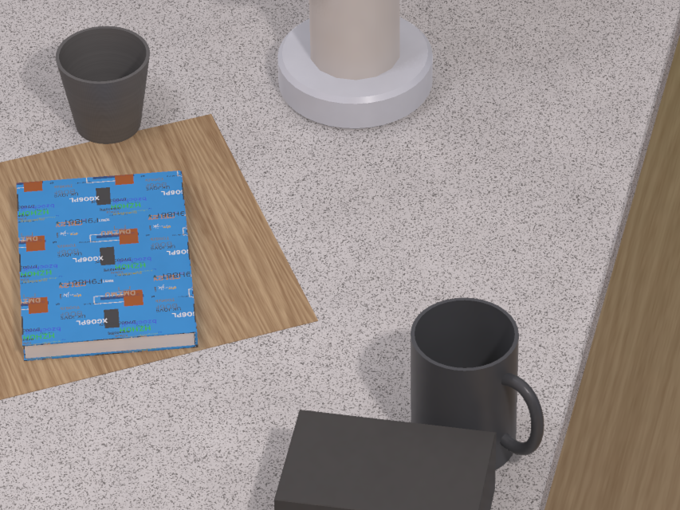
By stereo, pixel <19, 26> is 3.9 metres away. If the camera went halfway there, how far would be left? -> 1.95 metres
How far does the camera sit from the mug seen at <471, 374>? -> 3.22 metres
